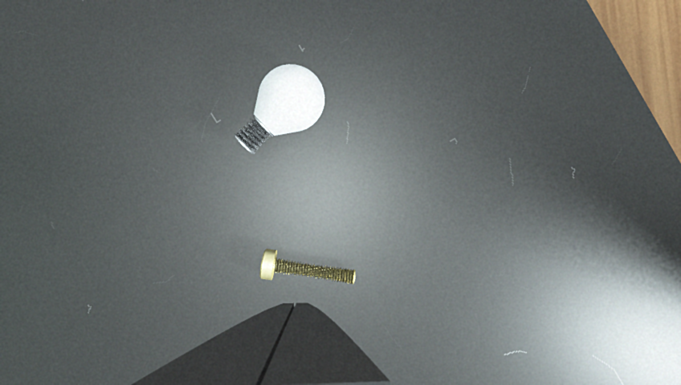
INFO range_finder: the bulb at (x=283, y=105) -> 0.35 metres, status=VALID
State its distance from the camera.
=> The distance from the camera to the bulb at (x=283, y=105) is 0.35 metres.
